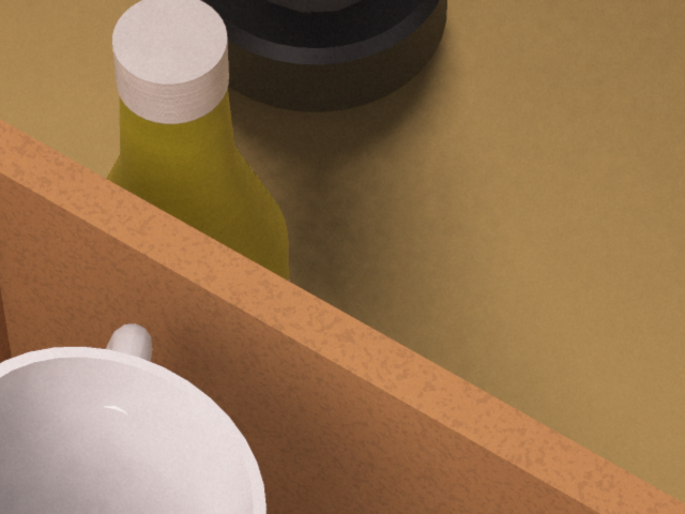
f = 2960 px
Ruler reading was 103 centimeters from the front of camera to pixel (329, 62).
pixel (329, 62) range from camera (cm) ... 103
